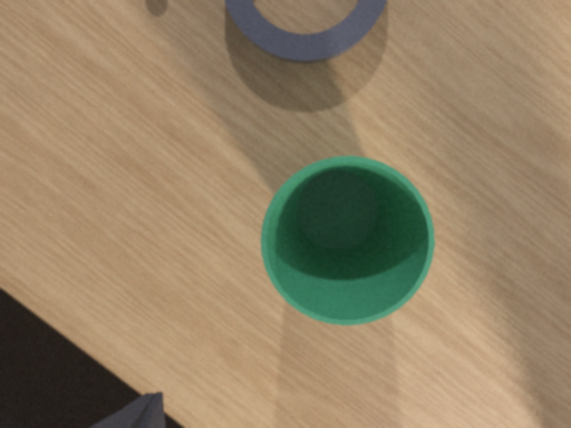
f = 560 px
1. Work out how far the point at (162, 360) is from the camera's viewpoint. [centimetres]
42 centimeters
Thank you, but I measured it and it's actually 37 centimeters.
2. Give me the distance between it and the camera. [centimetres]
37 centimeters
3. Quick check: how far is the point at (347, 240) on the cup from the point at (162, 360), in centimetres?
15 centimeters
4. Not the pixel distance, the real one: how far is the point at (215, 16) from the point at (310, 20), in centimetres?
6 centimeters
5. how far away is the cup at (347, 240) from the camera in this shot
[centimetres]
35 centimeters
